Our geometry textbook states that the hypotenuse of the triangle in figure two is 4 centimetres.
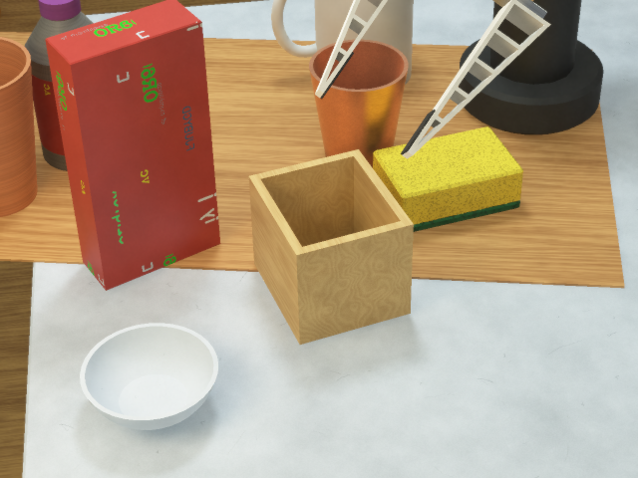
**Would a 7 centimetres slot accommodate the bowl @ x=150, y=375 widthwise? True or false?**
False

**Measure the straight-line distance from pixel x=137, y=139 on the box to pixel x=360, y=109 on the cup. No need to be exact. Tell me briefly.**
Going straight from pixel x=137, y=139 on the box to pixel x=360, y=109 on the cup covers 19 centimetres.

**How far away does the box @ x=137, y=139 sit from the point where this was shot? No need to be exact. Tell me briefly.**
The box @ x=137, y=139 is at a depth of 87 centimetres.

